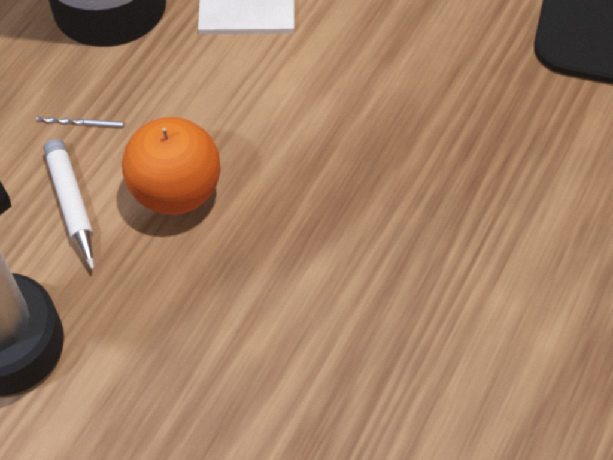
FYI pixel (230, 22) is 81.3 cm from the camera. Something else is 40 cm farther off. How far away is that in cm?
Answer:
121.3 cm
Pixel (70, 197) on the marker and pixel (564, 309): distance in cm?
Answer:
33.2 cm
